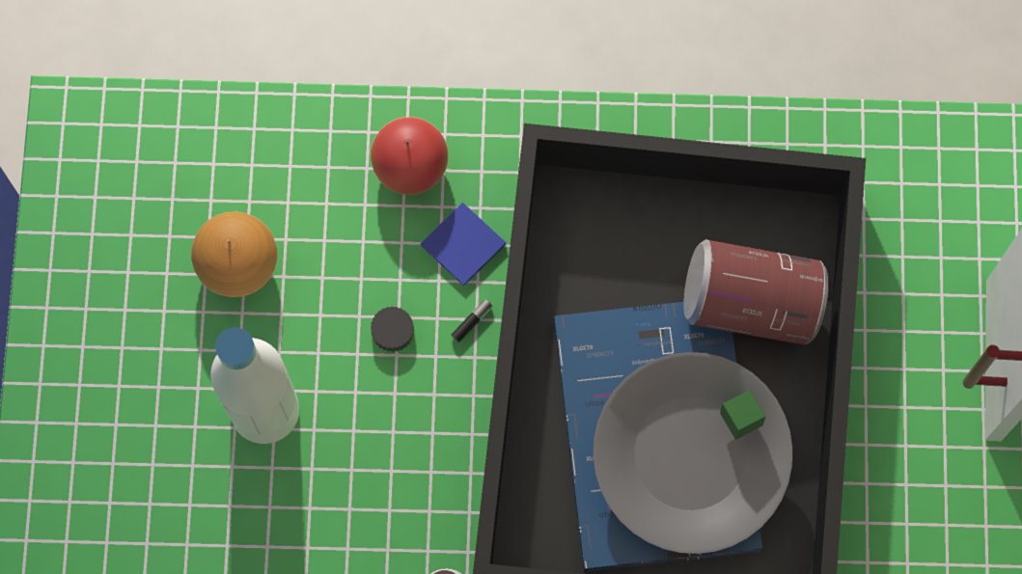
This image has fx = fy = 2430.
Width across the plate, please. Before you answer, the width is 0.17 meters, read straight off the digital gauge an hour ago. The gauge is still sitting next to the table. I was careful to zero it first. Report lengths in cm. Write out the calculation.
Physical size = 17.0 cm (your figure)
So the width is 17.0 cm.
